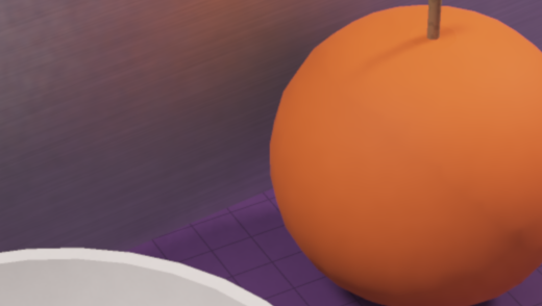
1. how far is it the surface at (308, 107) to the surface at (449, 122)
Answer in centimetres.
2.9cm
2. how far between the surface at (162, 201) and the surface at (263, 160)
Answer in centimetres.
2.6cm
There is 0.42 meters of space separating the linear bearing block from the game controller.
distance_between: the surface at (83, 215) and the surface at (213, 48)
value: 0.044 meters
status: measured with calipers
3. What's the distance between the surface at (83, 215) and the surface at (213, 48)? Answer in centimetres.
4.4cm
